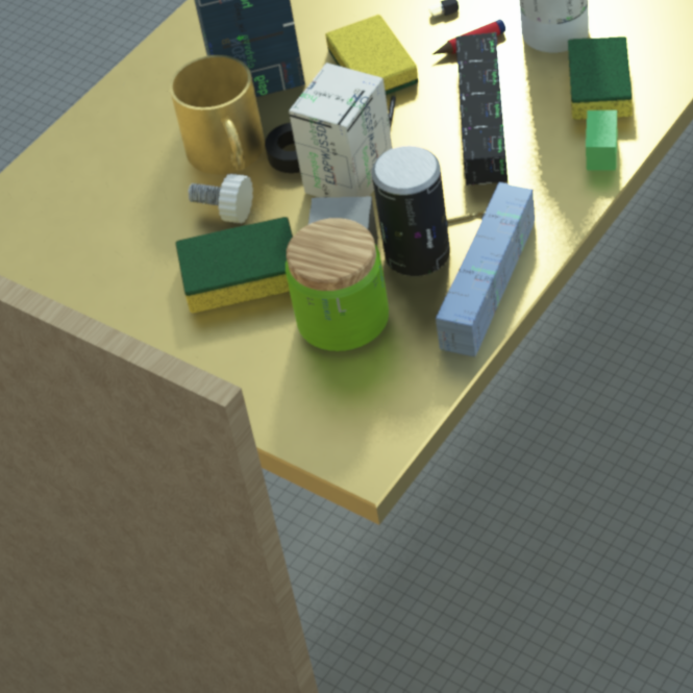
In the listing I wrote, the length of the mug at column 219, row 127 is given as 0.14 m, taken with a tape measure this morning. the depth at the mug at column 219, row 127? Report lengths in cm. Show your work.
Real size = 14.0 cm, as given
Edges: (203, 56), (232, 172)
Size in the image = √((232 - 203)² + (172 - 56)²) = 120 px
Focal length ≈ 1910 px
Distance = focal length · real size / size in the image = 1910 · 14.0 / 120 = 222.8 cm
